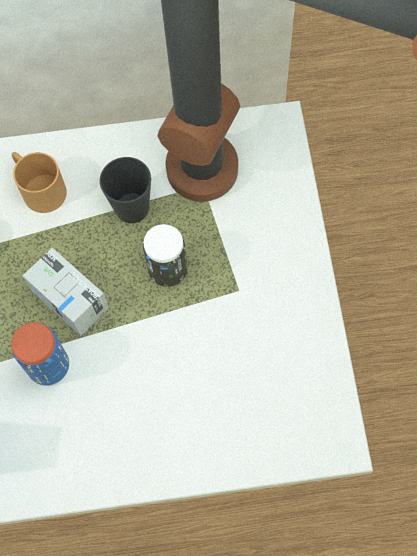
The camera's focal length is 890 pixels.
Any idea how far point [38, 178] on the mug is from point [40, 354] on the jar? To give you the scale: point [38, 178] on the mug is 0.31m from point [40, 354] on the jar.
Based on your figure, 0.31m.
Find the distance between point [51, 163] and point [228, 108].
It comes to 0.27m.
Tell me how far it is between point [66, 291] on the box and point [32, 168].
It comes to 0.21m.
